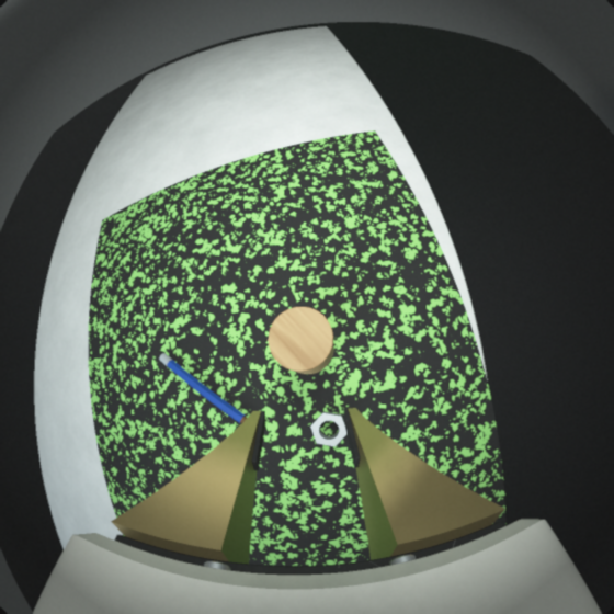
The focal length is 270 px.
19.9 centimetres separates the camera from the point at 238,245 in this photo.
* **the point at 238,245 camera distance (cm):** 19.9
